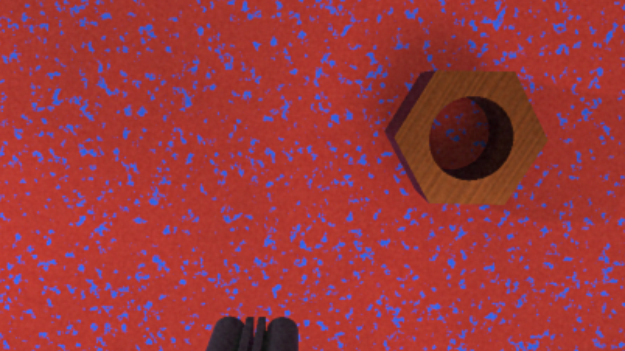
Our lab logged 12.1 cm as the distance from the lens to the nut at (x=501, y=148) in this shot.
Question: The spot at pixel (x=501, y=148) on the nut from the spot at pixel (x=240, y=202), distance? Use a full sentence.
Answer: A straight line from the spot at pixel (x=501, y=148) on the nut to the spot at pixel (x=240, y=202) would be 6.7 cm long.

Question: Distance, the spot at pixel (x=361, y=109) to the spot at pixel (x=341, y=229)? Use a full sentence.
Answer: The straight-line distance between the spot at pixel (x=361, y=109) and the spot at pixel (x=341, y=229) is 3.2 cm.

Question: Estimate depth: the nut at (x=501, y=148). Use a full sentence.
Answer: The distance from the camera to the nut at (x=501, y=148) is 12.1 cm.

